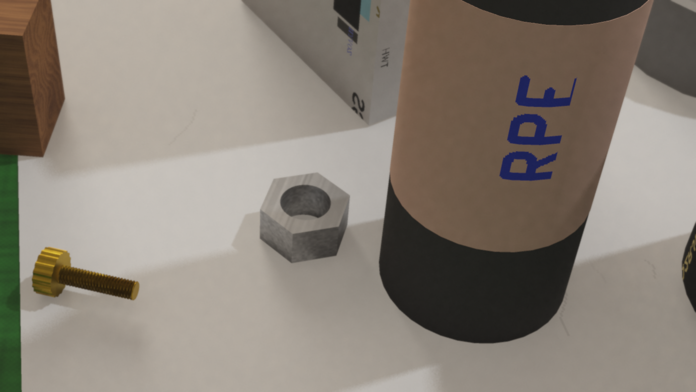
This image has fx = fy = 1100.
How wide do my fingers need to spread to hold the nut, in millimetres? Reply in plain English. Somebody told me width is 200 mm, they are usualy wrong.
Looks like 28 mm.
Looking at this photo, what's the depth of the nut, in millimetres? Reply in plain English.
Looks like 360 mm.
